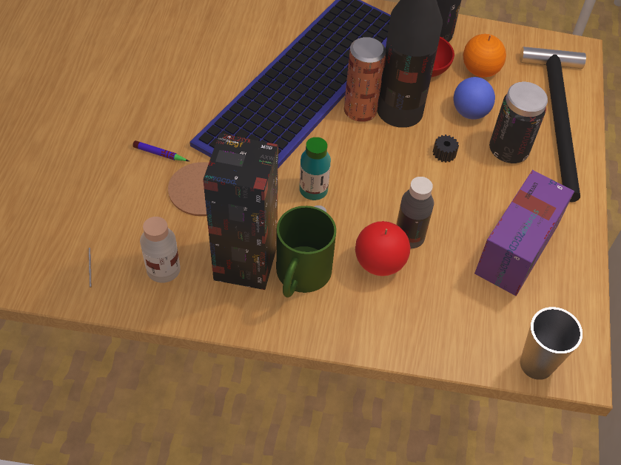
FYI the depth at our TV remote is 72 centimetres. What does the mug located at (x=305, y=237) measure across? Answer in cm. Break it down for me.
Depth ≈ 110.1 cm
Edges: (276, 250), (333, 252)
Size in the image = √((333 - 276)² + (252 - 250)²) = 57 px
Focal length ≈ 850 px
Actual size = depth × size in the image / focal length = 110.1 × 57 / 850 = 7.4 cm
